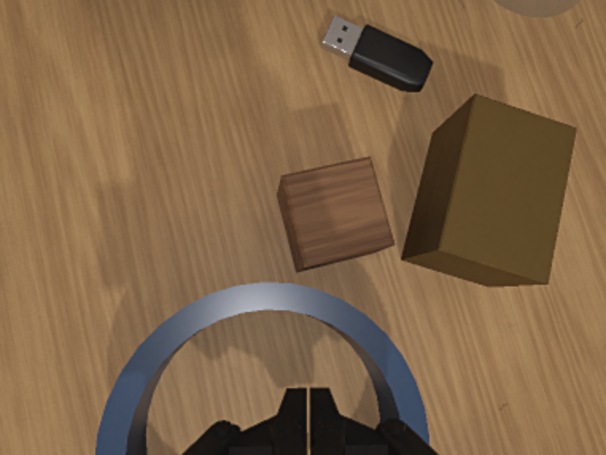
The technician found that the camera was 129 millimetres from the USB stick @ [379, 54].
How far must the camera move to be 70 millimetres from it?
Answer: 59 millimetres
